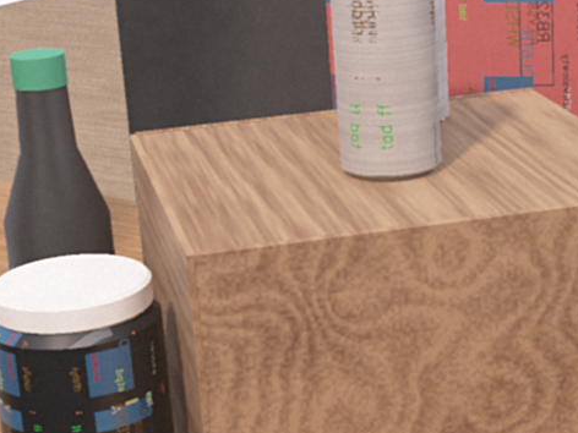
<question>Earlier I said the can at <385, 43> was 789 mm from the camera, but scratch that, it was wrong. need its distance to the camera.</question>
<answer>828 mm</answer>
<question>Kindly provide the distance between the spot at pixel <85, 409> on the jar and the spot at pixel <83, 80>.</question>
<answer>4447 mm</answer>
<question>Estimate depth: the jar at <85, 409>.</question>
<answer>797 mm</answer>
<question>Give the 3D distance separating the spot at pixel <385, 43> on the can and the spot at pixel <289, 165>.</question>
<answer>103 mm</answer>
